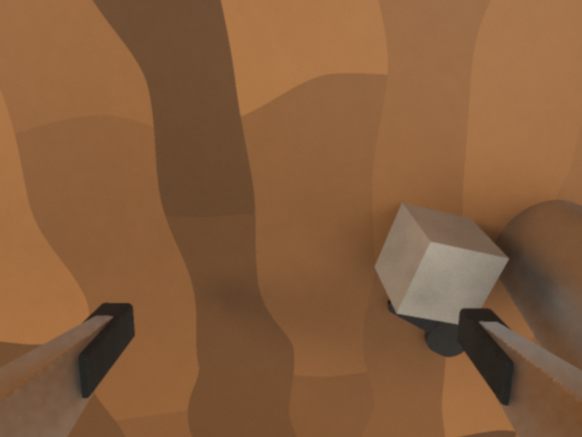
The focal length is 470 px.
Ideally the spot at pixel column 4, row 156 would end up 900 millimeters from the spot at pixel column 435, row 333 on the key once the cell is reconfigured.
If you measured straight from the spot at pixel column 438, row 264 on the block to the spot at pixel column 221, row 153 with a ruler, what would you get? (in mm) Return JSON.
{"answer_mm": 88}
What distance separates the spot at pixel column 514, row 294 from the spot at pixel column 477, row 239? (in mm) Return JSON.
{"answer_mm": 30}
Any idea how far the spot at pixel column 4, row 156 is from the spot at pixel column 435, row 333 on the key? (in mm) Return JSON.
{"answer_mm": 193}
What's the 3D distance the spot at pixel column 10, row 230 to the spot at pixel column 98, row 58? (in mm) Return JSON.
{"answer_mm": 76}
